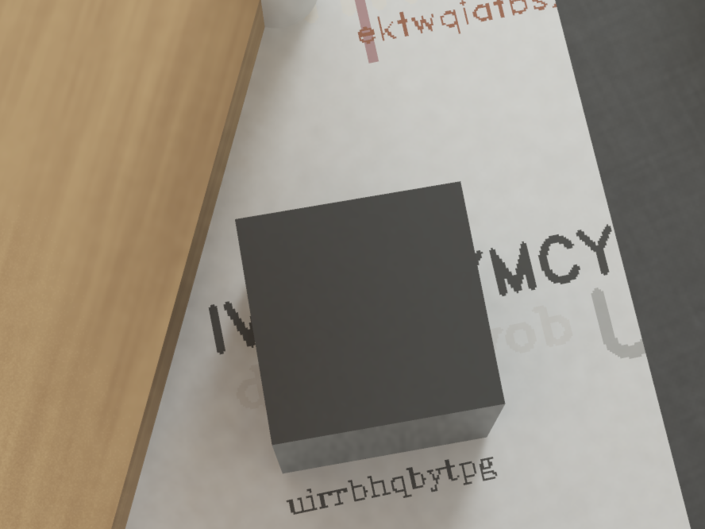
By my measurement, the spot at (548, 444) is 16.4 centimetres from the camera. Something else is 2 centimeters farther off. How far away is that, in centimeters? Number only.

18.4

